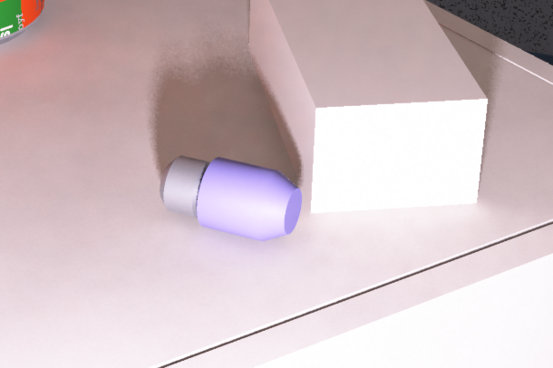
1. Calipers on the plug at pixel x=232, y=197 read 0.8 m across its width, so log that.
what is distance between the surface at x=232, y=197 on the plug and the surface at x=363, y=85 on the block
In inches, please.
2.1 inches
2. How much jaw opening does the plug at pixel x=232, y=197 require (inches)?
It looks closer to 0.8 inches, so I'd double-check that 0.8 m.
